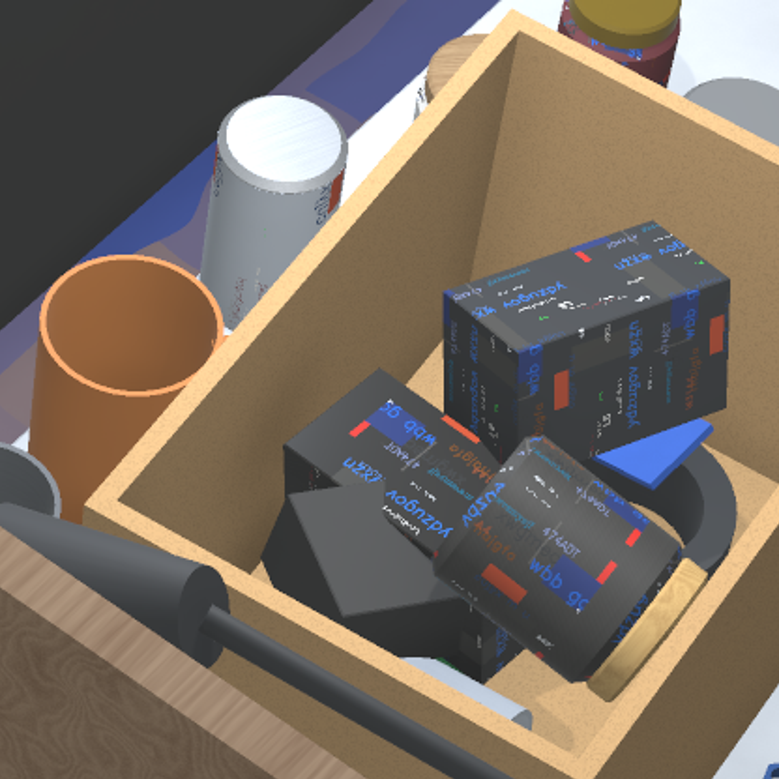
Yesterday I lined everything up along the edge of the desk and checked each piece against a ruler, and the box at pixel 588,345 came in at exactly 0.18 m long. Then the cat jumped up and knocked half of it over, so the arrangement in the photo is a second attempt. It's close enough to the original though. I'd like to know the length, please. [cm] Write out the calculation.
True size = 18.0 cm (given)
There's nothing to calculate: the length is 18.0 cm.
